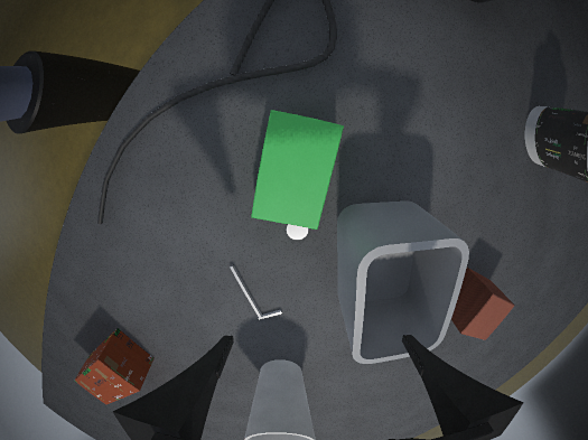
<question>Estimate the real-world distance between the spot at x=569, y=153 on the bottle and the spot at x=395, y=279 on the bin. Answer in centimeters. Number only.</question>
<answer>21.1</answer>
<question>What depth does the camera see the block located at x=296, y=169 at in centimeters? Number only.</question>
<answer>16.6</answer>
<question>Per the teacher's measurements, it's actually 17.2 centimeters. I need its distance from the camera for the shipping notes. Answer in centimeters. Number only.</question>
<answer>17.2</answer>
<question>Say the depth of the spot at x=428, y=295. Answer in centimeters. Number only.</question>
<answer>19.9</answer>
